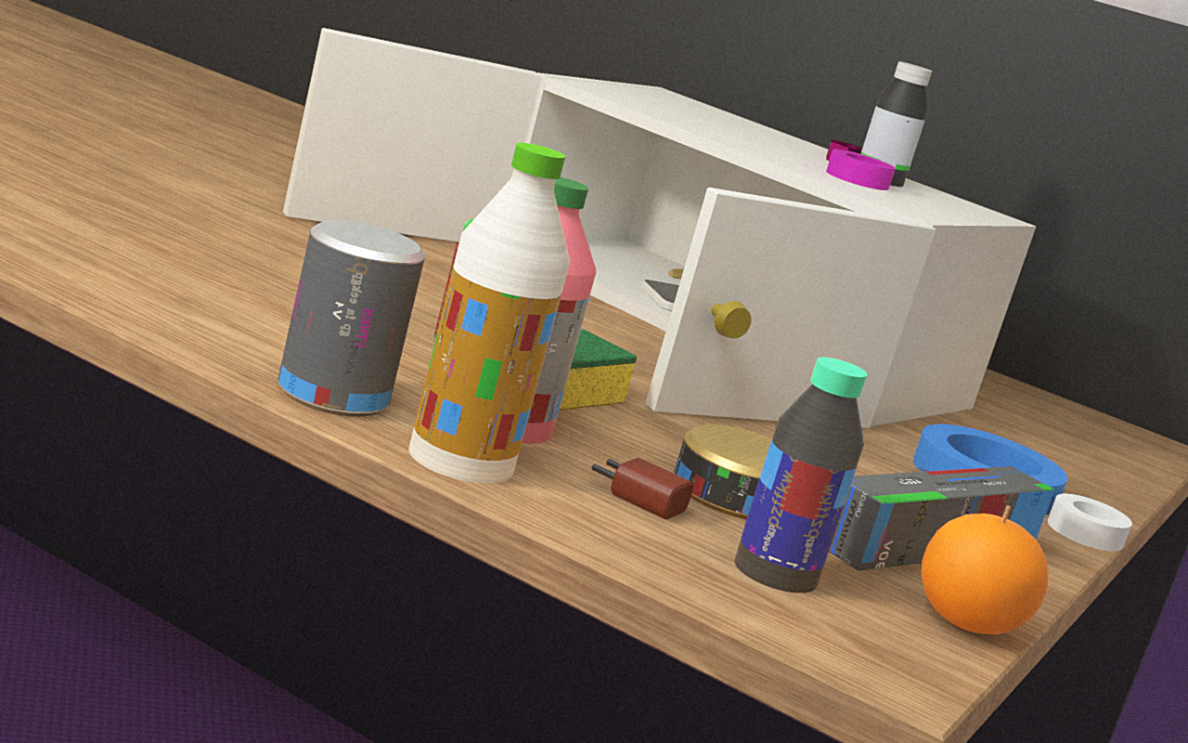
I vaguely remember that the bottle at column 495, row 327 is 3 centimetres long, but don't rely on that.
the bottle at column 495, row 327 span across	6.6 centimetres
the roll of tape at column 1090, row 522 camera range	119.3 centimetres
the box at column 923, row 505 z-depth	104.6 centimetres
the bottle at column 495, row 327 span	20.6 centimetres
